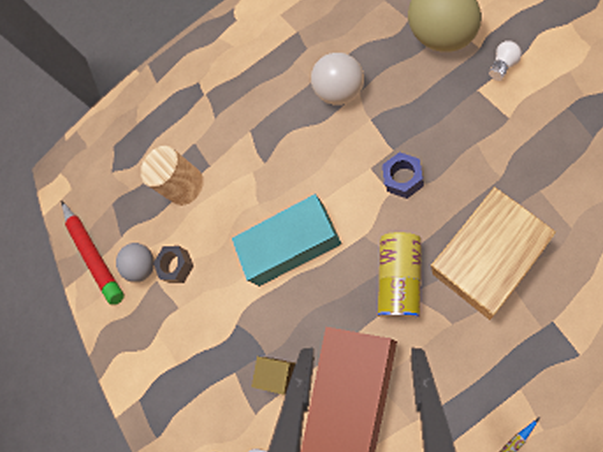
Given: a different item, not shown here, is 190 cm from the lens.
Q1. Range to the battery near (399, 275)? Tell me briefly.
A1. Roughly 26 cm from the viewpoint.

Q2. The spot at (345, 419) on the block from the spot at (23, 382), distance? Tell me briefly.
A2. approx 183 cm

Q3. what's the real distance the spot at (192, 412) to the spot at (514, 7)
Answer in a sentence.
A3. It comes to 41.2 cm.

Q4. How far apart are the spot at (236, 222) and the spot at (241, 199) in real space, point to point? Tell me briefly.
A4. 1.8 cm

